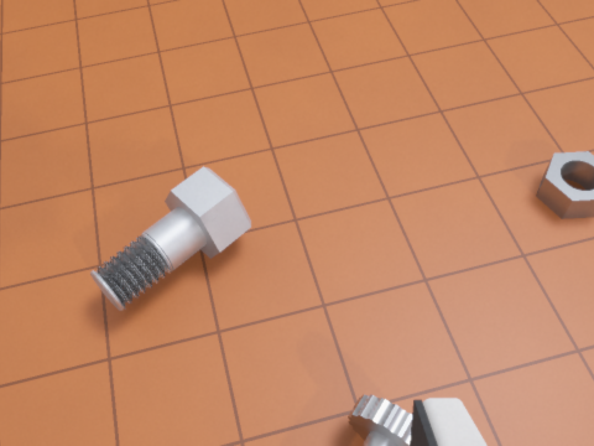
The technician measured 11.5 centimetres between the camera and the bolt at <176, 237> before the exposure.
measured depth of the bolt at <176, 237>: 11.5 centimetres
